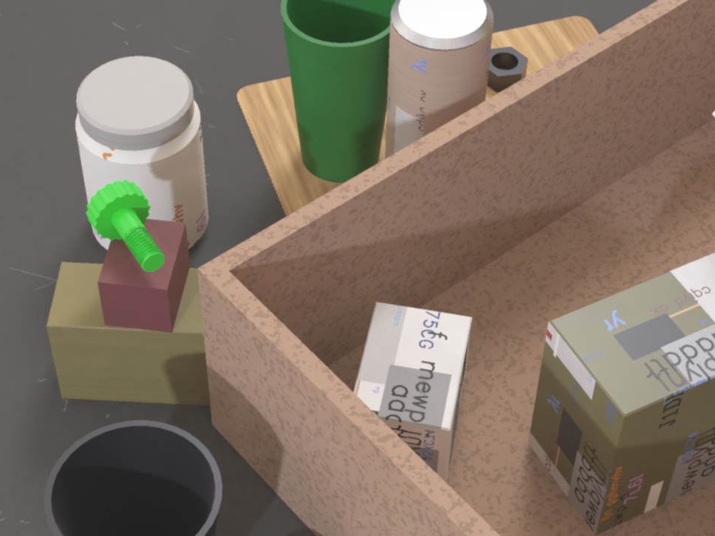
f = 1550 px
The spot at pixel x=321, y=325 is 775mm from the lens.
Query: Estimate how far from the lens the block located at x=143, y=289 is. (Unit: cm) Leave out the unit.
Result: 72.5
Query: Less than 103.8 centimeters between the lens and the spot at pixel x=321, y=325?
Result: Yes
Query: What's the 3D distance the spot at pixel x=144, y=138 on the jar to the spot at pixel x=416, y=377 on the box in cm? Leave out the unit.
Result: 18.9
